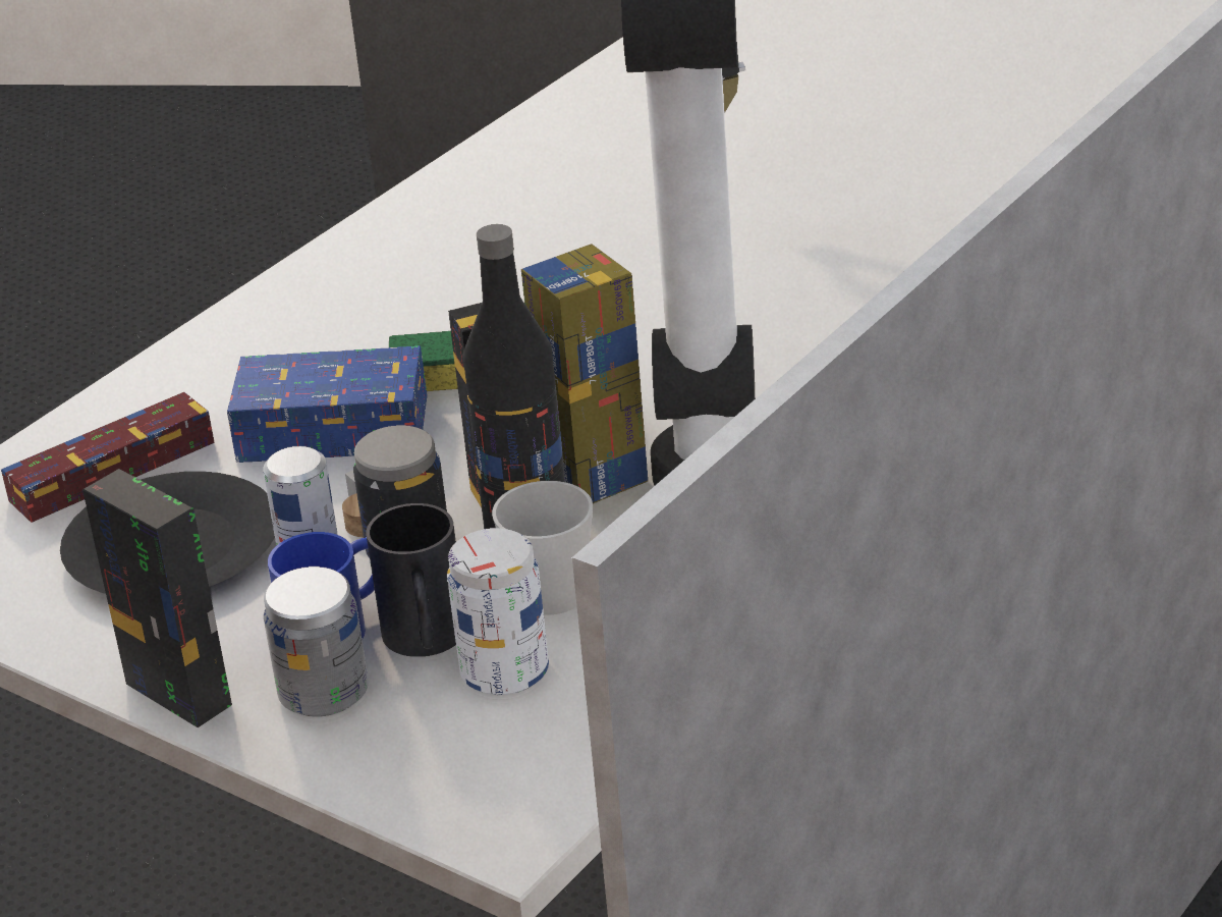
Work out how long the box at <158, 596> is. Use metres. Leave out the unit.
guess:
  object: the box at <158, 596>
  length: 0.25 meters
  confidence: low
0.21
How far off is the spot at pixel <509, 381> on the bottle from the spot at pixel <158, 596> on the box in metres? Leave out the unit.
0.35
